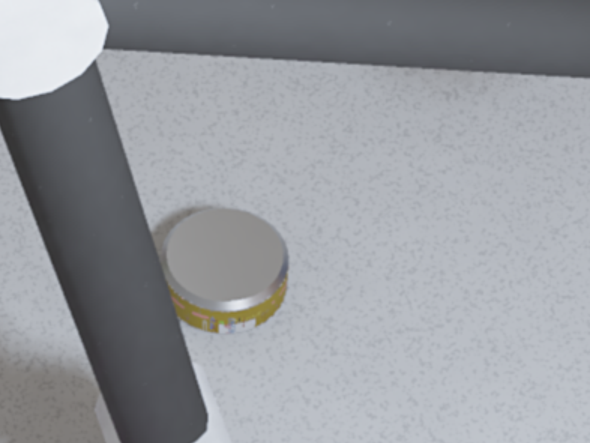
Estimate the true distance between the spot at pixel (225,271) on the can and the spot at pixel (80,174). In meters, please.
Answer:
0.479
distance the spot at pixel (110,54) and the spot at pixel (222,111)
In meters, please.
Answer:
0.096
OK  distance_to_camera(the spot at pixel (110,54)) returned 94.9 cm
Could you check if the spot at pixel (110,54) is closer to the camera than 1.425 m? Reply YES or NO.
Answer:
YES.
